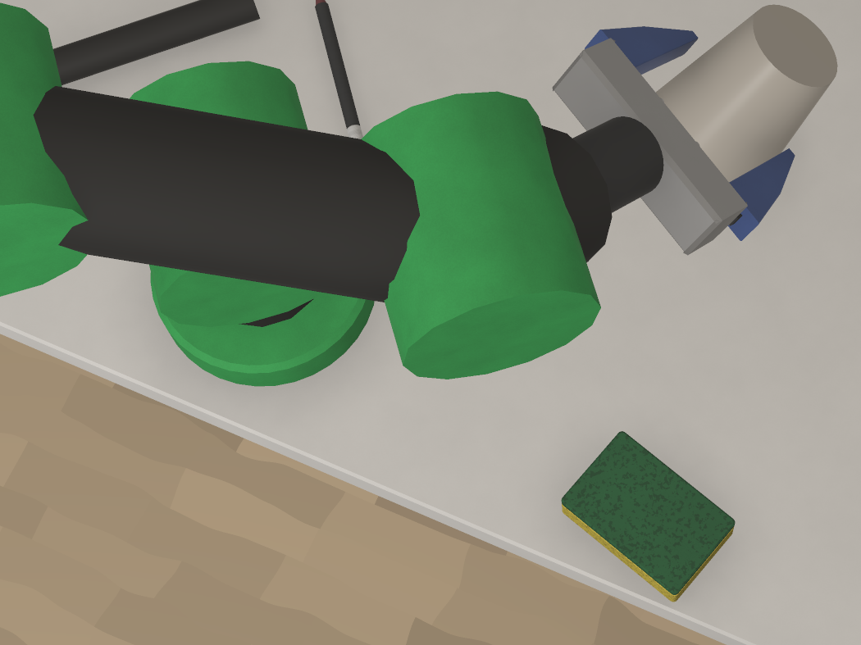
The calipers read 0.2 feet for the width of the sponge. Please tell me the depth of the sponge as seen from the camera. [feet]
The depth is 3.8 feet.
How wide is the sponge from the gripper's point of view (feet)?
0.2 feet wide.
